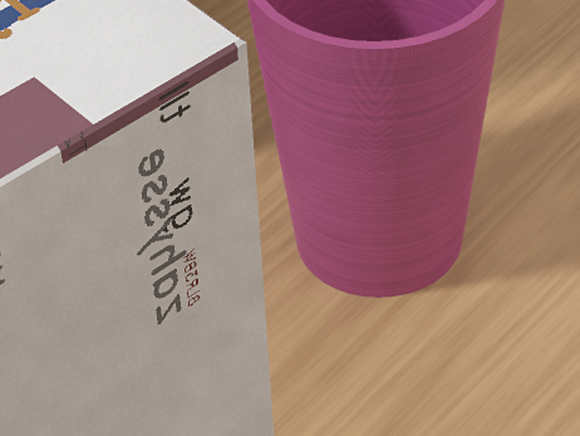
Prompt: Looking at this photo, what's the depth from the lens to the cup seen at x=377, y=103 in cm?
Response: 53.8

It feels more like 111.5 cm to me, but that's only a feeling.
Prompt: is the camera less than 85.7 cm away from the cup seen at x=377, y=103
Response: yes

